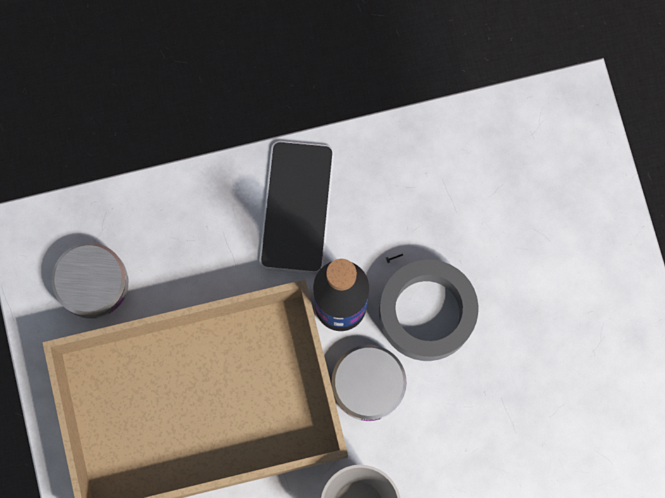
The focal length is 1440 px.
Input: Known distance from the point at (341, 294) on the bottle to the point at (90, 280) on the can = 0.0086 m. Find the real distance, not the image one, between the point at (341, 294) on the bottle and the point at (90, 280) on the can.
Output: 0.0086 m can't be right. It looks like about 0.33 m.
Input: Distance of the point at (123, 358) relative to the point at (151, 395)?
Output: Around 0.05 m.
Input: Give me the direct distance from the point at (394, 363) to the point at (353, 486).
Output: Around 0.15 m.
